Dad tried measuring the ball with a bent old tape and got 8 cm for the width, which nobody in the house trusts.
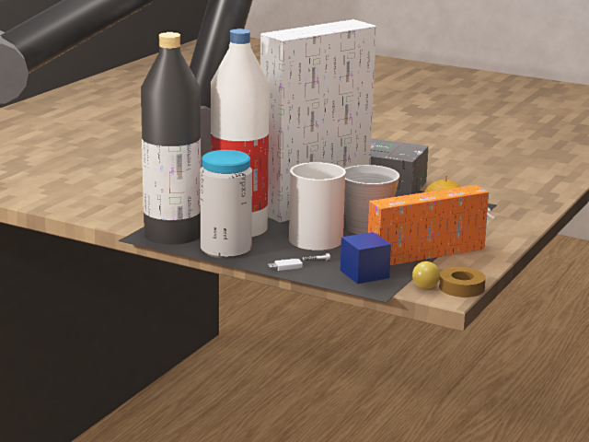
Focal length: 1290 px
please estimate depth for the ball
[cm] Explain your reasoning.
Real span ~ 3.7 cm
Edges: (417, 265), (436, 284)
Span in pixels = sqrt((436 - 417)**2 + (284 - 265)**2) = 27 px
Depth = focal length * real span / span in pixels = 1290 * 3.7 / 27 = 176.8 cm
